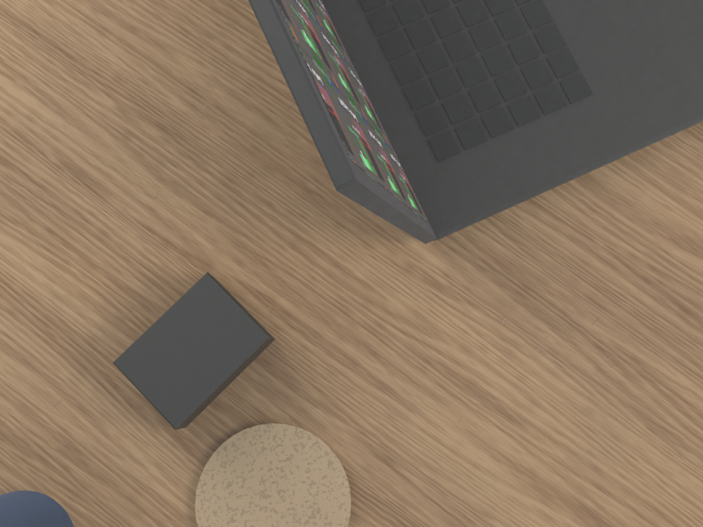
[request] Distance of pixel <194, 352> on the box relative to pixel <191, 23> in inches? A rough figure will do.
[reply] Approximately 9 inches.
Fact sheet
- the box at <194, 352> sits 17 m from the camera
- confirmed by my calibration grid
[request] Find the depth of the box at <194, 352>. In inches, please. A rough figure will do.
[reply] I think there's been a mix-up: it looks like 17 inches, not 17 m.
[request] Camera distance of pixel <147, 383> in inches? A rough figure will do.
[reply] Approximately 17 inches.
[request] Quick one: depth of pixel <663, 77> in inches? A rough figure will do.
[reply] Approximately 19 inches.
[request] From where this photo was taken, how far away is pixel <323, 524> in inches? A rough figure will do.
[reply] Approximately 17 inches.
